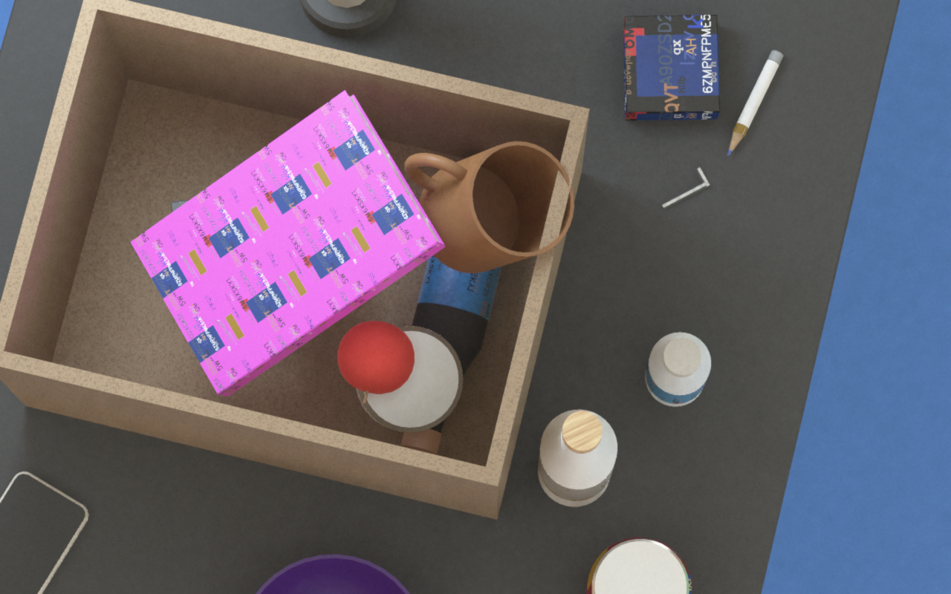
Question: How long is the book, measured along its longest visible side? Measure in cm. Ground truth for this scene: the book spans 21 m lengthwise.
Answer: About 21cm, going by the photo. Is 21 m a typo?

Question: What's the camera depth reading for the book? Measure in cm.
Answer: Approx. 246cm.

